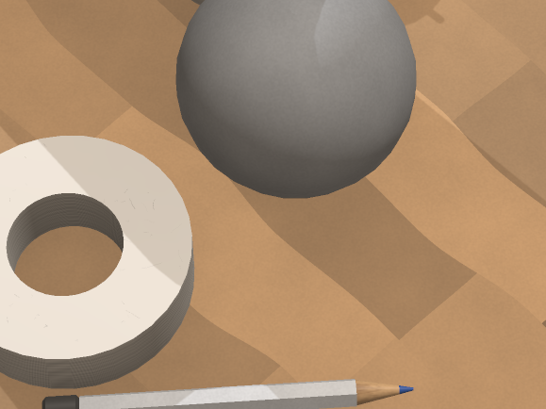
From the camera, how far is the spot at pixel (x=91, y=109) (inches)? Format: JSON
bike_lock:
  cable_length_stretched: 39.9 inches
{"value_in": 23.7}
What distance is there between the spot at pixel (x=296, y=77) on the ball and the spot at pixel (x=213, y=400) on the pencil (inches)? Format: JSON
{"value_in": 3.5}
